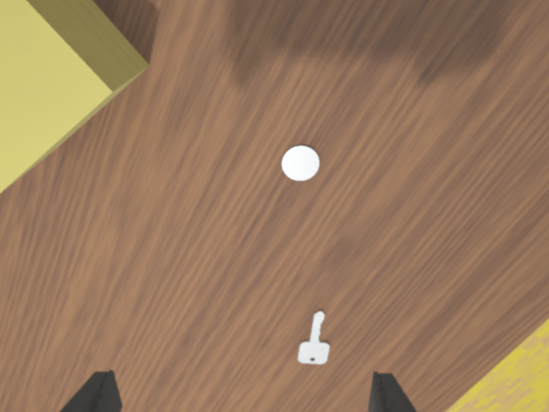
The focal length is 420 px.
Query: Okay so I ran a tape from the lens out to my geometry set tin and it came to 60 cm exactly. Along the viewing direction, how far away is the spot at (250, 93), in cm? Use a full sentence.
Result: The depth at the spot at (250, 93) is 23.2 cm.
